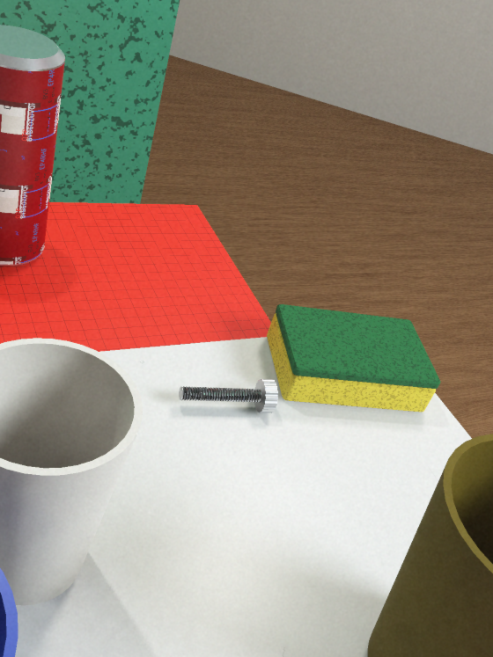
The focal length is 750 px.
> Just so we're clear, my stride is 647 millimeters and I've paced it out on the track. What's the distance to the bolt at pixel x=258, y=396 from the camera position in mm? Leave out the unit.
419
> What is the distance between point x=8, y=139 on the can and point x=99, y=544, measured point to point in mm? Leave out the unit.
226
